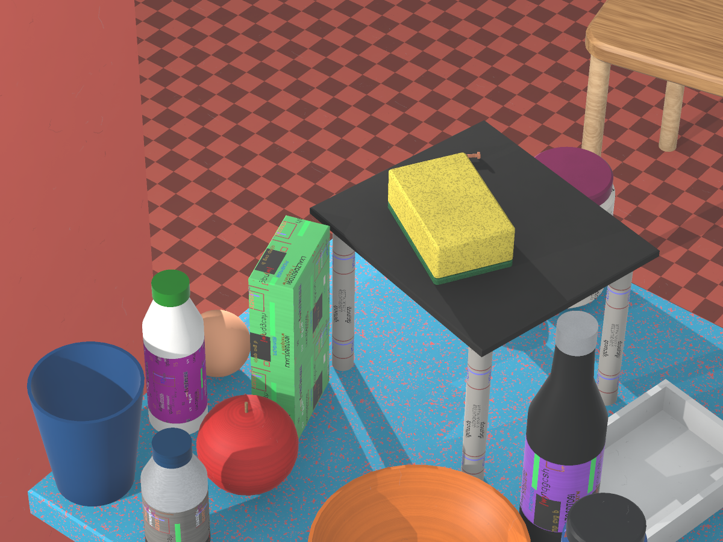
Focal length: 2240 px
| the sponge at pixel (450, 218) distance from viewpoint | 1.73 m |
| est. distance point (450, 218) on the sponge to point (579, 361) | 0.18 m |
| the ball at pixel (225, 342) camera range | 1.86 m |
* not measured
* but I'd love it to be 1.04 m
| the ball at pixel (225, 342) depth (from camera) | 1.86 m |
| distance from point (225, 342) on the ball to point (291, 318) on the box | 0.13 m |
